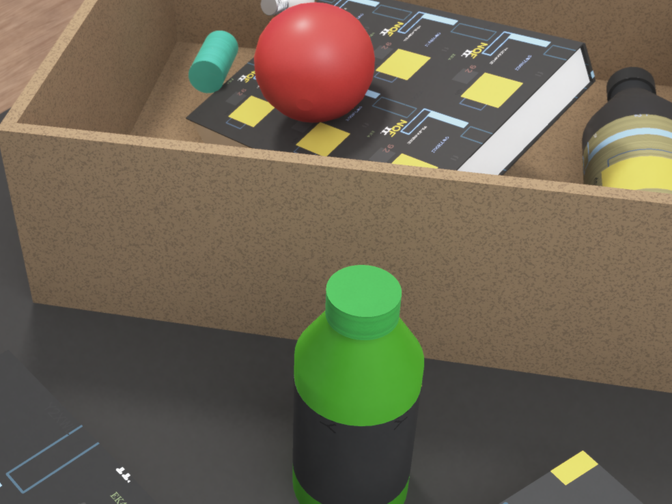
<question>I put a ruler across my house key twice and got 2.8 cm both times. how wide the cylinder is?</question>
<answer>Around 2.3 cm</answer>
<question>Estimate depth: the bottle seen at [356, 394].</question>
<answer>Around 42 cm</answer>
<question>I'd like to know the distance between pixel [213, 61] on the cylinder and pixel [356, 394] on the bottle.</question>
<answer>Around 32.1 cm</answer>
